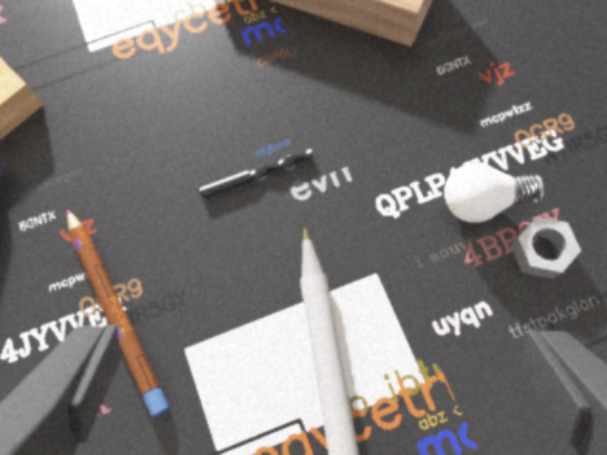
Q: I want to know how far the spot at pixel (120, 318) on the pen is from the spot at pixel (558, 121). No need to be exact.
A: about 25 centimeters
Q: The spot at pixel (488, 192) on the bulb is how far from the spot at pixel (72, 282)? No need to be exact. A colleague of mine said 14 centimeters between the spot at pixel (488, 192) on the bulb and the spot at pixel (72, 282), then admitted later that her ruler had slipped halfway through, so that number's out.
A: about 22 centimeters
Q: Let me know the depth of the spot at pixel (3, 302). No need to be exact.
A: about 30 centimeters
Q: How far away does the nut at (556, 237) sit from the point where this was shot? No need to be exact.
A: about 29 centimeters
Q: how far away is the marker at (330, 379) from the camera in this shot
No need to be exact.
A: about 27 centimeters
